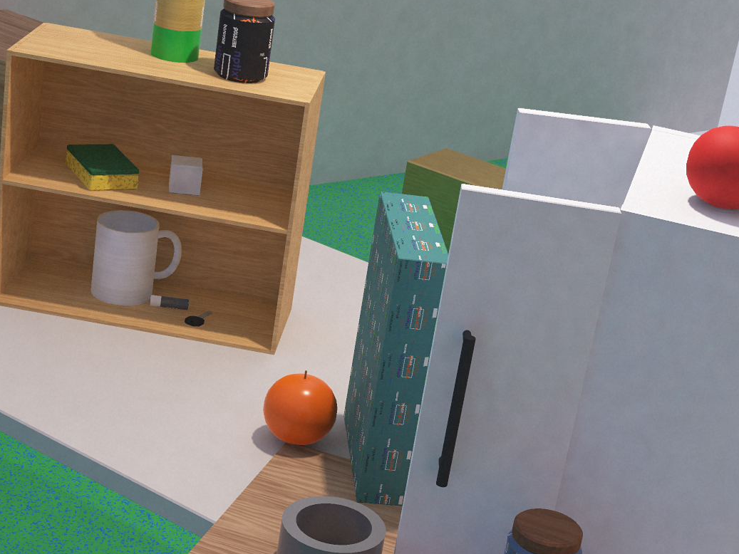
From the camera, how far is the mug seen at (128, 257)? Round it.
I'd estimate 2 m.
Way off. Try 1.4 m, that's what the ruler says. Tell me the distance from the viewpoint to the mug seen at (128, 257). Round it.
According to the information above, 1.4 m.
